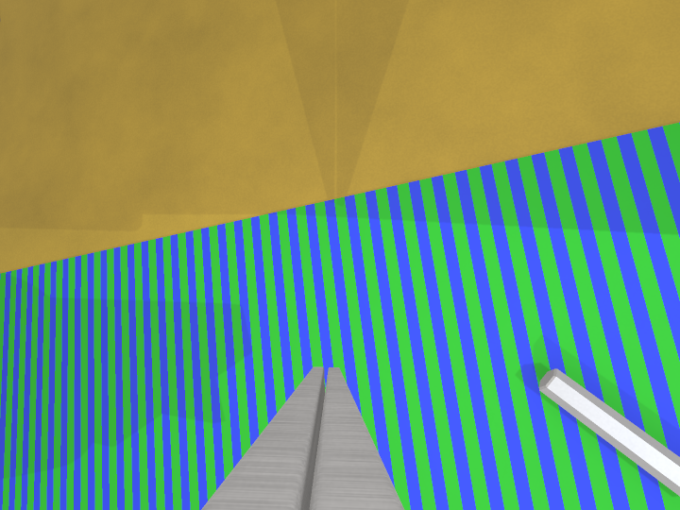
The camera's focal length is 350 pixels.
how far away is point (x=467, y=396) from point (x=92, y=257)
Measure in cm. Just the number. 19.1
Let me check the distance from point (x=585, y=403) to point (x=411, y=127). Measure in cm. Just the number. 11.3
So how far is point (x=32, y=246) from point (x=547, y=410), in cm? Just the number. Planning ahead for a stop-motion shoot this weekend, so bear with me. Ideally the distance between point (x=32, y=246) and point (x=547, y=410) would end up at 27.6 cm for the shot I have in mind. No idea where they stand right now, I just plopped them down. 26.3
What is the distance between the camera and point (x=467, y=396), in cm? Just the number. 12.2
